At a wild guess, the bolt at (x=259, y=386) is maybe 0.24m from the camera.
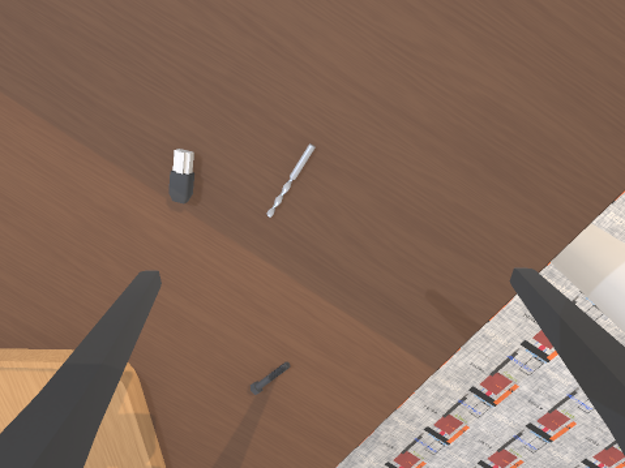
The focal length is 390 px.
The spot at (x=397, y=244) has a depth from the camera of 0.277m.
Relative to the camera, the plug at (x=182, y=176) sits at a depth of 0.267m.
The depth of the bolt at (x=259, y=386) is 0.329m.
